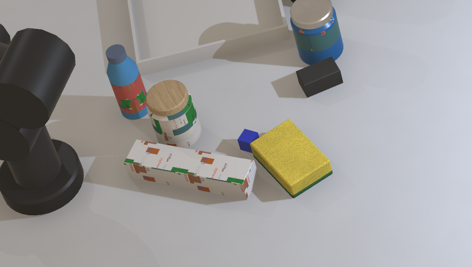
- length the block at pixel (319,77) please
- approximately 0.06 m
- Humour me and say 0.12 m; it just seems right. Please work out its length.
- approximately 0.06 m
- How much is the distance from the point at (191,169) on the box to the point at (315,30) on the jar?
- approximately 0.29 m
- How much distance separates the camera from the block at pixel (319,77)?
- approximately 2.88 m
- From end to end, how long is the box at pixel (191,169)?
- approximately 0.2 m
